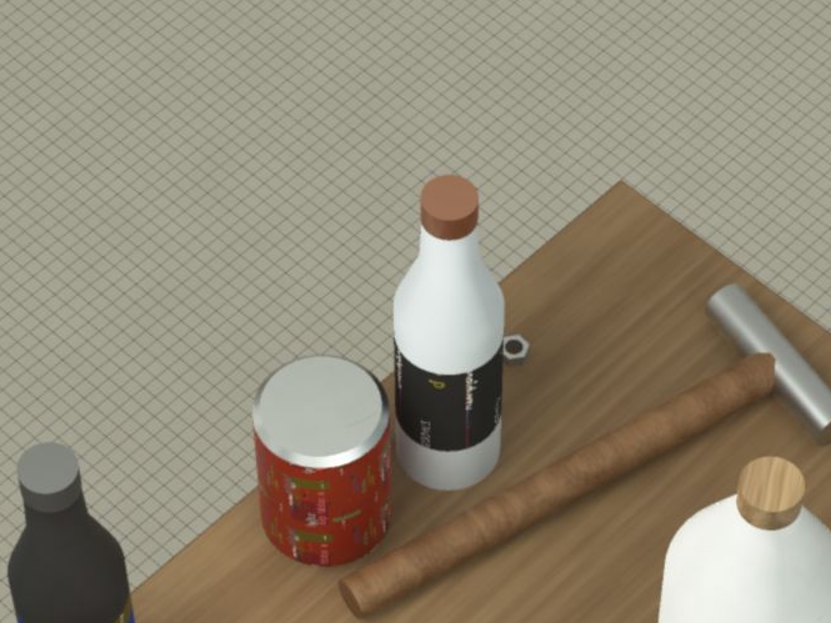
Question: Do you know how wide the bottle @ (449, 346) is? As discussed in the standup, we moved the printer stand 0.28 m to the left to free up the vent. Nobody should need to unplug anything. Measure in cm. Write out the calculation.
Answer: Distance ≈ 168.5 cm
Opposite edges: (394, 332), (502, 332)
Span in pixels = 502 - 394 = 108 px
Focal length ≈ 3140 px
Real span = distance * span in pixels / focal length = 168.5 * 108 / 3140 = 5.8 cm
